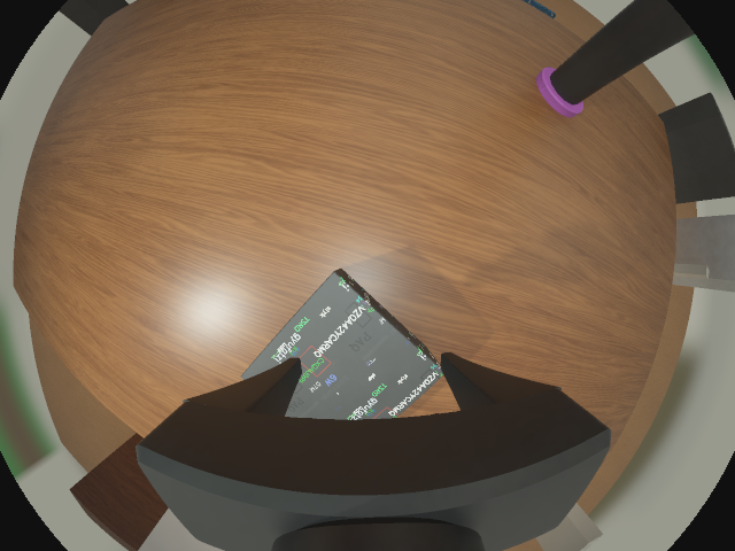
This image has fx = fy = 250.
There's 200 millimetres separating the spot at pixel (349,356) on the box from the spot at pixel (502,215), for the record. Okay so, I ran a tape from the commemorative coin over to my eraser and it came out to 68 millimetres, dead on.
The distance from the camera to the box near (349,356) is 171 millimetres.
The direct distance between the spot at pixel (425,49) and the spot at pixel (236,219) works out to 295 millimetres.
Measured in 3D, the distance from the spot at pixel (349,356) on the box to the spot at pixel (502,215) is 200 millimetres.
